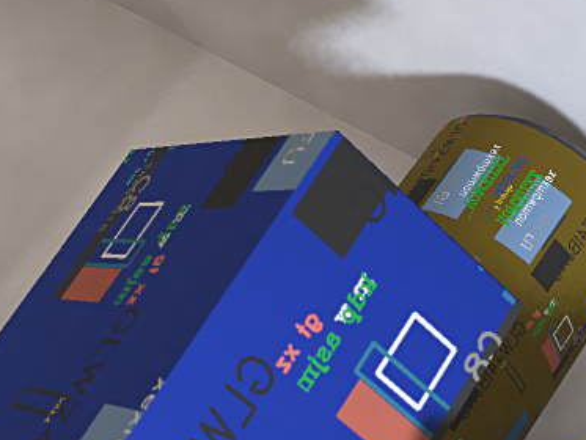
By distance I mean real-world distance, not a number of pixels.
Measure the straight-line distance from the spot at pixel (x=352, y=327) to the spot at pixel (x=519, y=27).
Around 158 millimeters.
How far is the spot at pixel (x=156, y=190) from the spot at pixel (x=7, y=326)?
Around 55 millimeters.
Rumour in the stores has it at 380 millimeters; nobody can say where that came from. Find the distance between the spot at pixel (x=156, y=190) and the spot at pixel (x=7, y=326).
Around 55 millimeters.
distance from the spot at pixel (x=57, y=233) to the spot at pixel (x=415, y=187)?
Around 136 millimeters.
